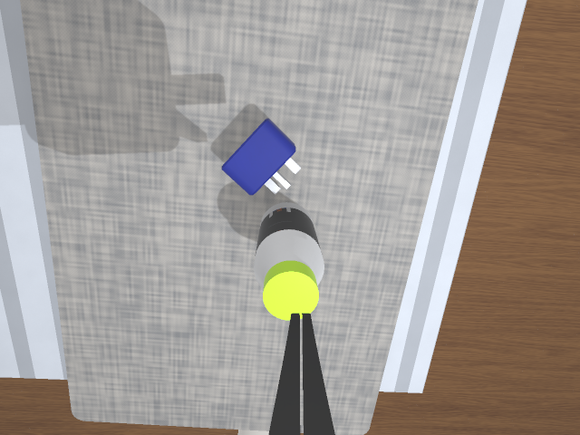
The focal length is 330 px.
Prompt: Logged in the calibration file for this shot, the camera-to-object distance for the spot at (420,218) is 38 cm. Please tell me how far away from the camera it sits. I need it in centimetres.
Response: 38 cm

